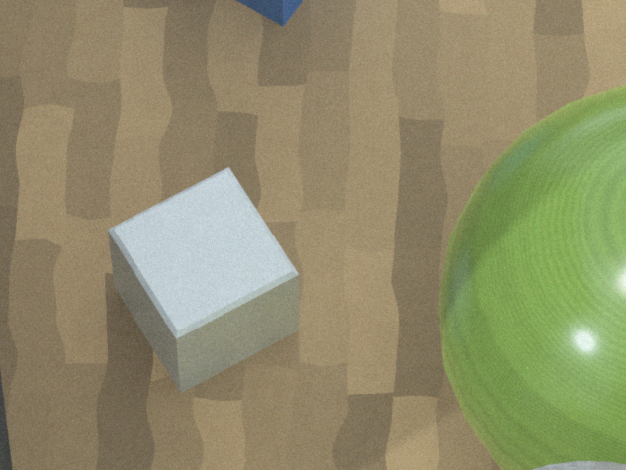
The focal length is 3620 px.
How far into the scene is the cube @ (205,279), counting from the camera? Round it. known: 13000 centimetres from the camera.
That 13000 centimetres doesn't fit this picture. I'd estimate 66 centimetres.
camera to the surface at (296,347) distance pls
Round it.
68 centimetres.
